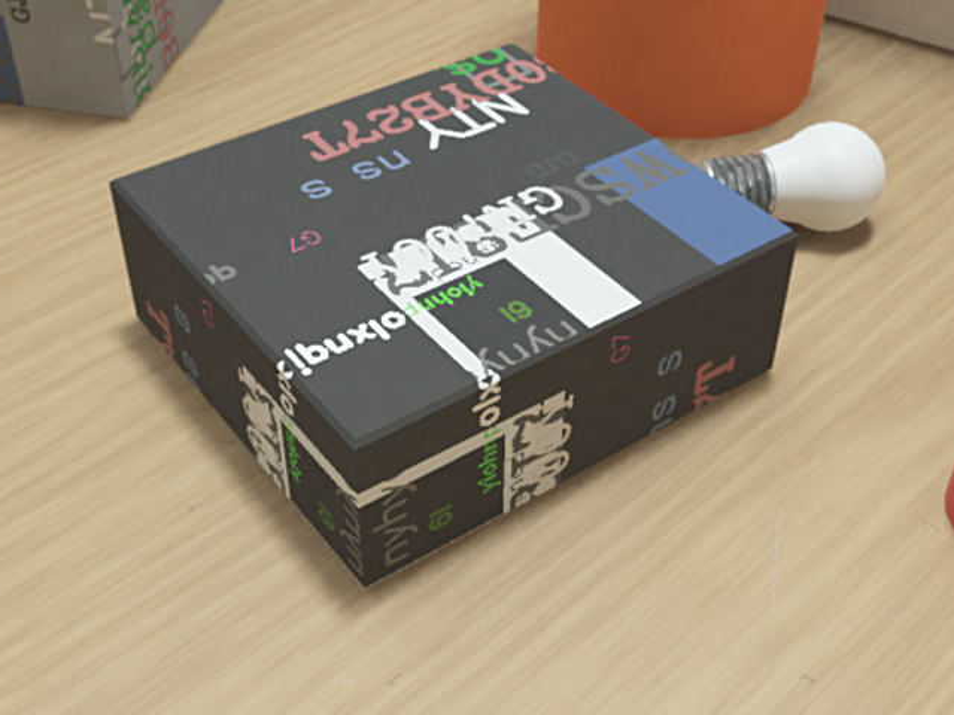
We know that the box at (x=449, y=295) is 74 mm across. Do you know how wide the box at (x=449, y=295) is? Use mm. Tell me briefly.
74 mm wide.
